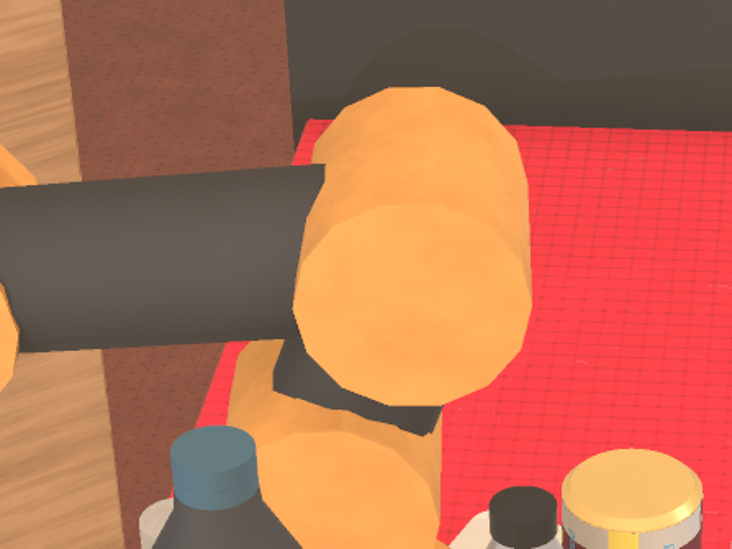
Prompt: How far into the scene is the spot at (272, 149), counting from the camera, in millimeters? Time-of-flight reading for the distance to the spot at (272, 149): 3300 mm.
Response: 3300

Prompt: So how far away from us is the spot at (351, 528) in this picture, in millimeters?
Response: 1064

